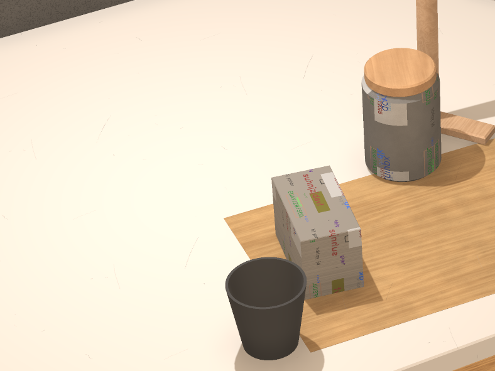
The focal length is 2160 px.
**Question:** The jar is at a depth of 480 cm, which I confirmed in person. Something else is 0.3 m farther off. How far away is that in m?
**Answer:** 5.1 m

